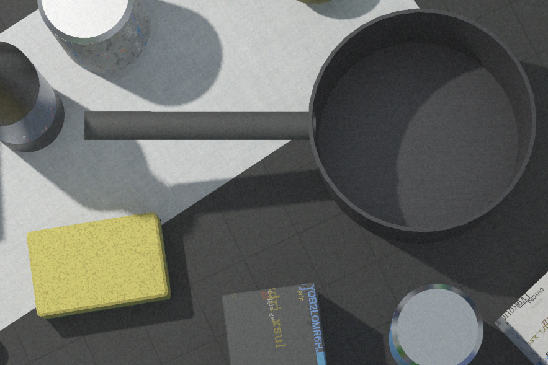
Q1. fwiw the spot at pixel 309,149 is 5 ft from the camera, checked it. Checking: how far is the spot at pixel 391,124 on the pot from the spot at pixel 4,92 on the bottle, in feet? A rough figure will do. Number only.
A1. 1

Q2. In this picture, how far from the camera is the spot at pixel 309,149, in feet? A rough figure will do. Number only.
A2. 5

